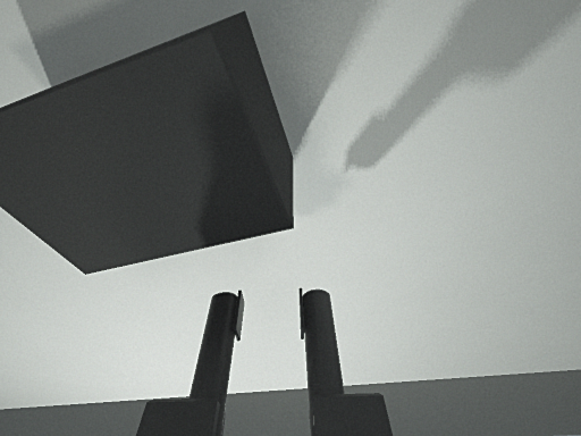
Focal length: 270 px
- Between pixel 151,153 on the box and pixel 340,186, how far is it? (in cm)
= 9.5
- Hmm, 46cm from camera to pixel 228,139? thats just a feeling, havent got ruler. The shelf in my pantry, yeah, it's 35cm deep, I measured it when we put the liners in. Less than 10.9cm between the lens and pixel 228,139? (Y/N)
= Y
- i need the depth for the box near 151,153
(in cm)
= 7.3
